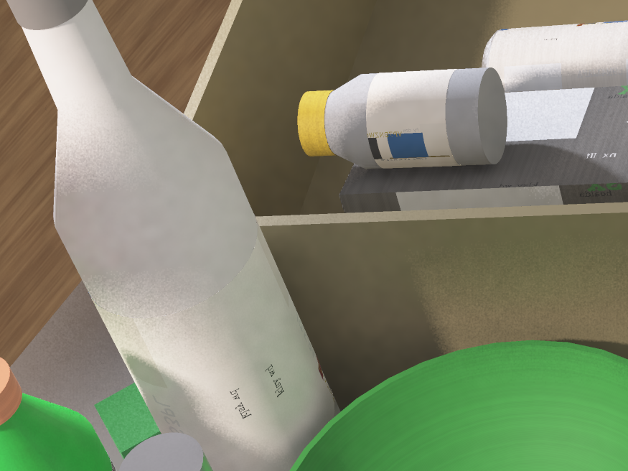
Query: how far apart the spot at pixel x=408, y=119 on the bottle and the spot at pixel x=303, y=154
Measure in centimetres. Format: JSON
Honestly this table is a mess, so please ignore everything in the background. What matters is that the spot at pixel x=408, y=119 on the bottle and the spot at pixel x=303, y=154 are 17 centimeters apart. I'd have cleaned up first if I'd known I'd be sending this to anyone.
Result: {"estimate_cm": 17}
